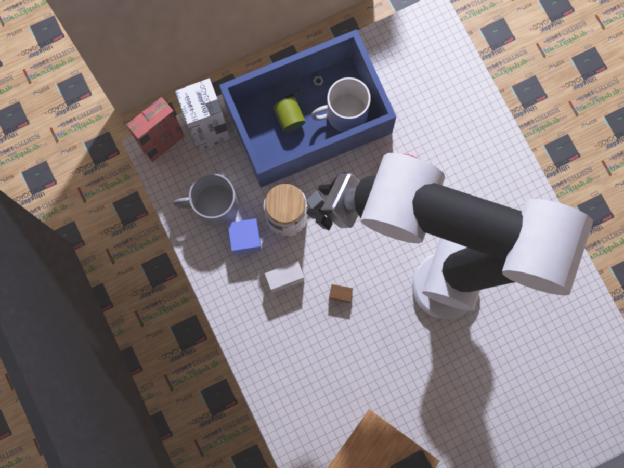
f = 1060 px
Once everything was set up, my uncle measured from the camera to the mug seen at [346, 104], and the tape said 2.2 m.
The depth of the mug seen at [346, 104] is 2.2 m.
